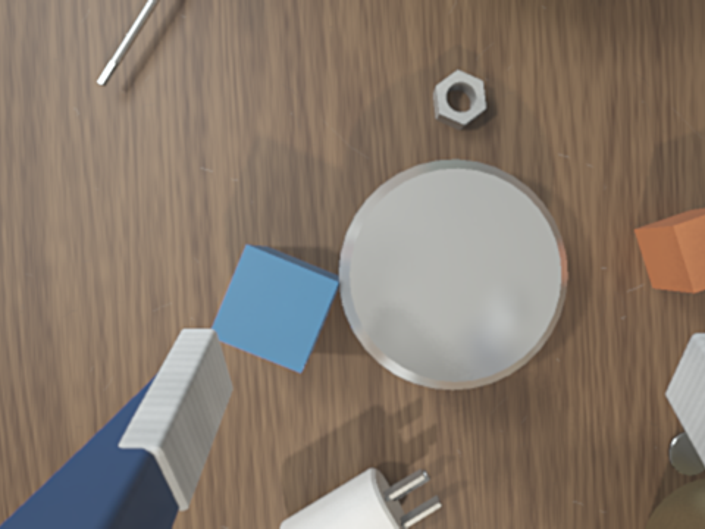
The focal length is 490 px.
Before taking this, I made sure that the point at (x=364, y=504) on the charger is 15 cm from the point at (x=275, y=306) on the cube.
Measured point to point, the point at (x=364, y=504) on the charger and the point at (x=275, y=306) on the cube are 15 cm apart.
